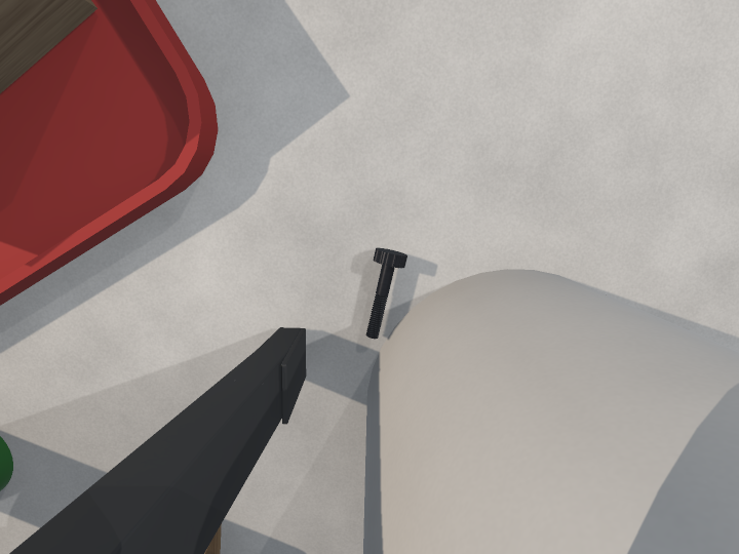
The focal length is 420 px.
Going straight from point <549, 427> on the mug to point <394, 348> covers 0.067 meters.
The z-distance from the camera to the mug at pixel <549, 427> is 0.052 meters.
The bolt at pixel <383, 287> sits 0.123 meters from the camera.
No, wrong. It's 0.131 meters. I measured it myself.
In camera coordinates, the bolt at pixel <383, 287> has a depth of 0.131 meters.
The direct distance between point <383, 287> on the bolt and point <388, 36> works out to 0.075 meters.
